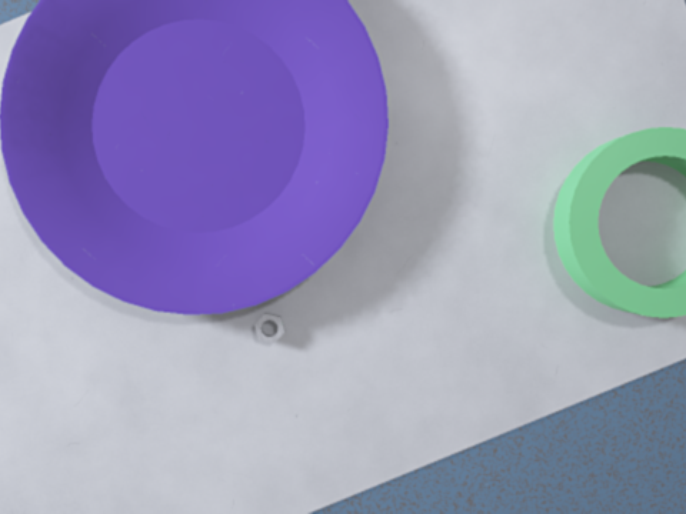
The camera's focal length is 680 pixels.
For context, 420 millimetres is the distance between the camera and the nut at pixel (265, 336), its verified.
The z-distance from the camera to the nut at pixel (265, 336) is 420 millimetres.
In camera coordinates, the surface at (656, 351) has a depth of 443 millimetres.
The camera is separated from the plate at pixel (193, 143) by 421 millimetres.
